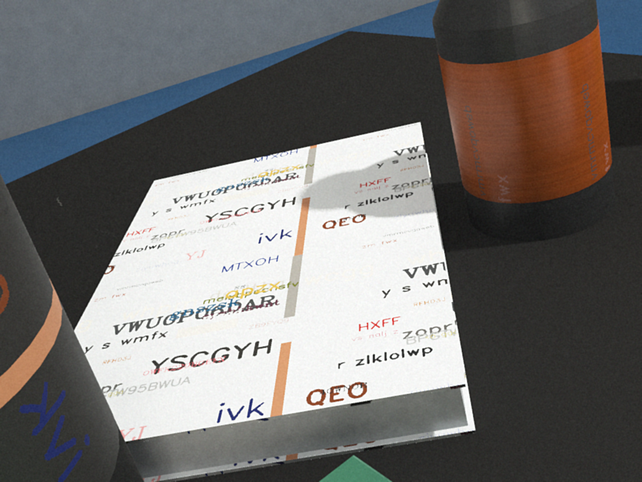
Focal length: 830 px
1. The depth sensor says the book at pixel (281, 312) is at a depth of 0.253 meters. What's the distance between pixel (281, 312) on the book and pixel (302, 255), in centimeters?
3.4
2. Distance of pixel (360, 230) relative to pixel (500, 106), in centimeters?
6.3
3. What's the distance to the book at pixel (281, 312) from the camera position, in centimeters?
25.3
